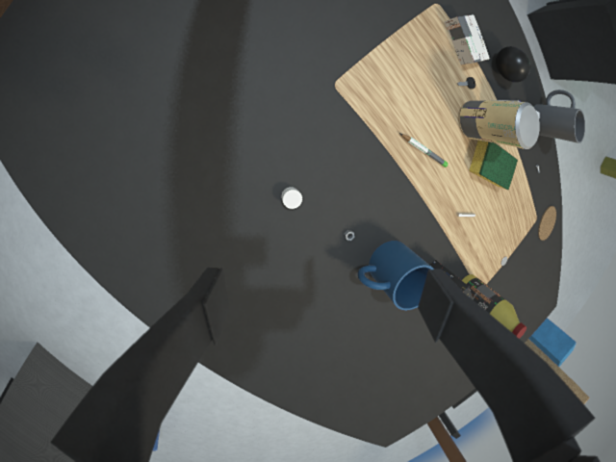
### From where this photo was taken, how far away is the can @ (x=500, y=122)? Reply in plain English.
Estimated at 27.9 centimetres.

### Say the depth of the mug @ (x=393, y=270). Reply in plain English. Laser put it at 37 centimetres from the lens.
It's 37 centimetres away.

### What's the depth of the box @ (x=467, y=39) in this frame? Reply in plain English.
That's 28.9 centimetres.

